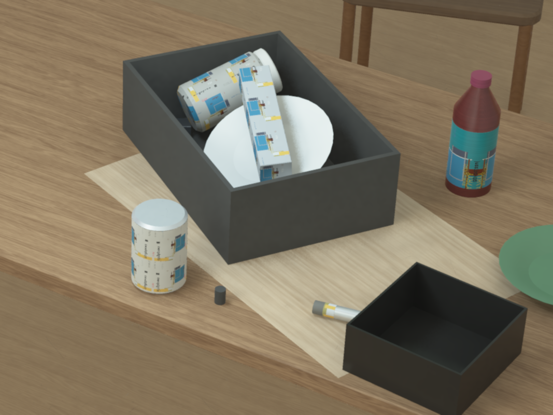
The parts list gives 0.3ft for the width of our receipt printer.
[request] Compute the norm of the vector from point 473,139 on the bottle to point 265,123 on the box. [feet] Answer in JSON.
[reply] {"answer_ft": 1}
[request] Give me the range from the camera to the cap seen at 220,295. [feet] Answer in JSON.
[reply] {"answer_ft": 8.3}
